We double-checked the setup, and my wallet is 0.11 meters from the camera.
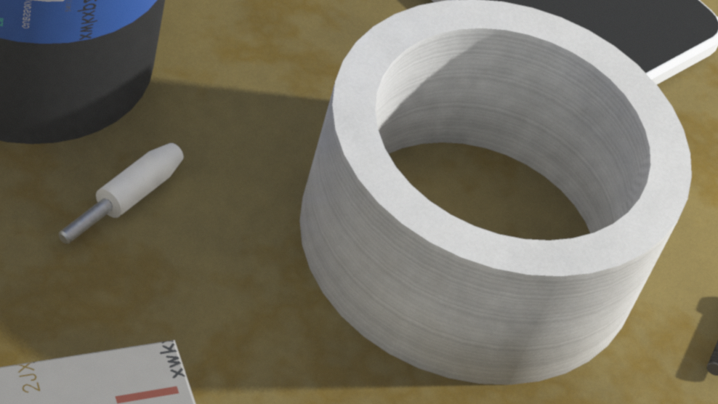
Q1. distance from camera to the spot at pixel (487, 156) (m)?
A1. 0.555 meters

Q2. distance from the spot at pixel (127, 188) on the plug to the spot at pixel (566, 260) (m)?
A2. 0.123 meters

